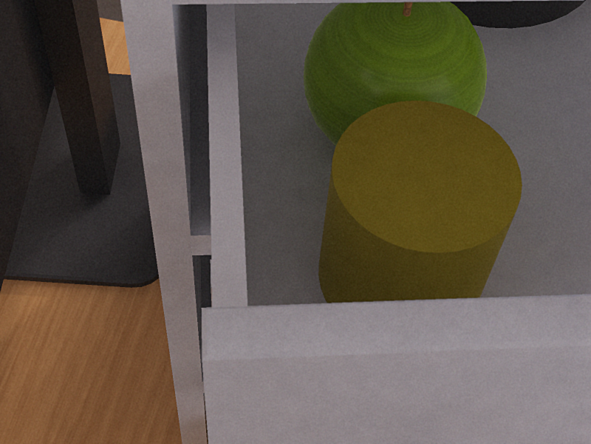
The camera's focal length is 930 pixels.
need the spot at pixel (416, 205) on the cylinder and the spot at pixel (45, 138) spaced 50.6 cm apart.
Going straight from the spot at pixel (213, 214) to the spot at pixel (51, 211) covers 56.5 cm.
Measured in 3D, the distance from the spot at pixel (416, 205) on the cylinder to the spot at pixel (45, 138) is 60.1 cm.
